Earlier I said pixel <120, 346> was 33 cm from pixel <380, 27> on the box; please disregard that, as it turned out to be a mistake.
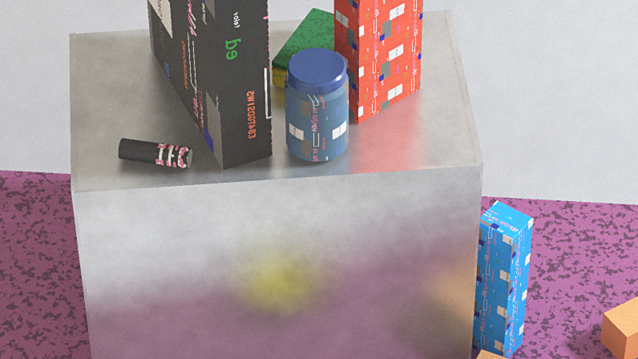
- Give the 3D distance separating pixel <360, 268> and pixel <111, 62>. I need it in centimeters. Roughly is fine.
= 33
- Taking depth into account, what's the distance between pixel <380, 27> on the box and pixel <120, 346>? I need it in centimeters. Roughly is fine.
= 45
